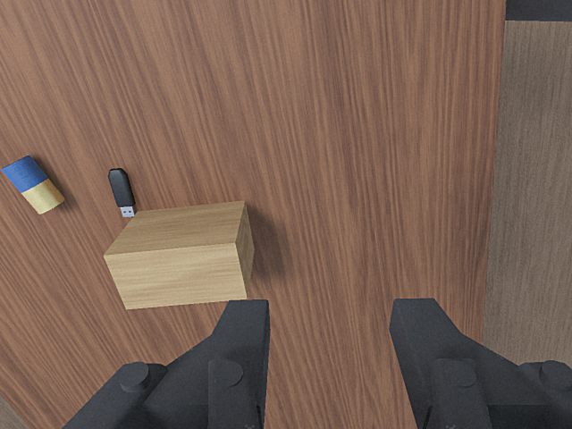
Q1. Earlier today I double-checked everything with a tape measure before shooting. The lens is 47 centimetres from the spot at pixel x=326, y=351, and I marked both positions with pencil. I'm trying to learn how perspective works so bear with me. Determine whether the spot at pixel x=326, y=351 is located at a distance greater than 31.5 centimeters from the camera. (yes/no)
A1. yes

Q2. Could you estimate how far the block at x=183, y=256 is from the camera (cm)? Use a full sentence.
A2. Measured from the camera, the block at x=183, y=256 is 30.6 centimeters away.

